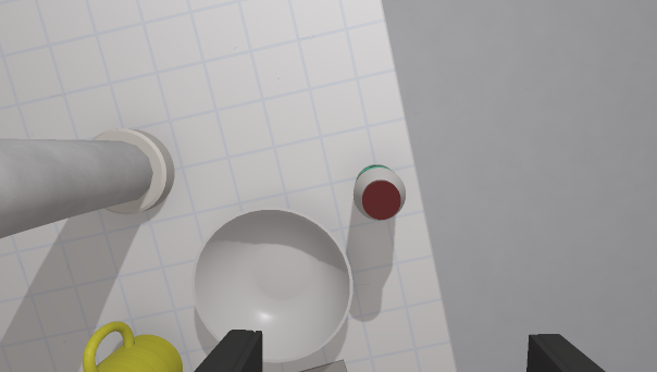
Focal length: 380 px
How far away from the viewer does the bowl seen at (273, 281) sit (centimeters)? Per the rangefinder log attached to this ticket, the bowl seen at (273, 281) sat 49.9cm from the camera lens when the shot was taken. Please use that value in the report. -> 49.9cm
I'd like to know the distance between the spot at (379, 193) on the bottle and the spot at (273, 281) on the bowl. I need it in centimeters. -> 23cm
